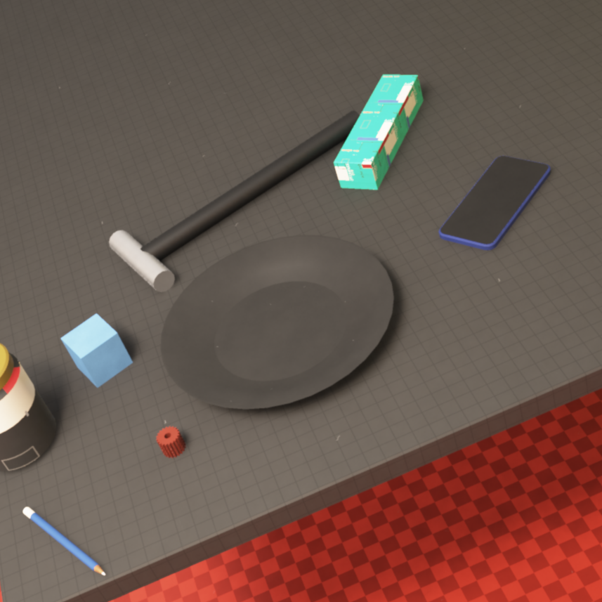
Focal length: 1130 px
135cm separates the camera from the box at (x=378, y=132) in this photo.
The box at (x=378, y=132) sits 135cm from the camera.
